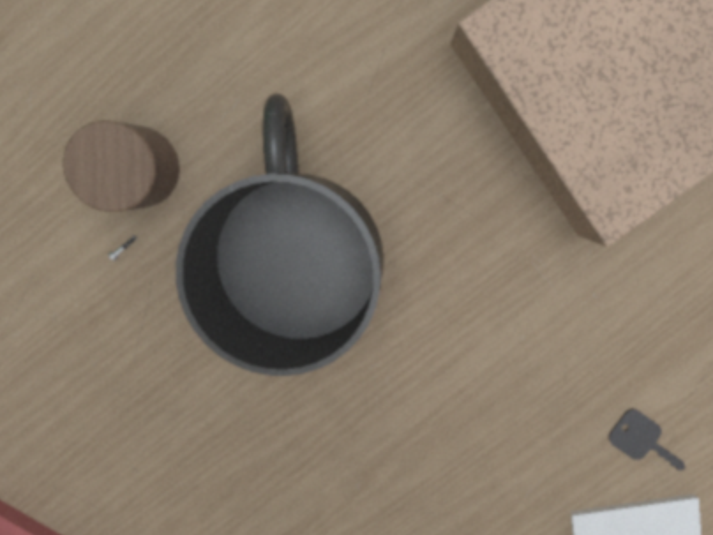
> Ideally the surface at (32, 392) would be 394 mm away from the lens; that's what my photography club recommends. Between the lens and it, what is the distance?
475 mm
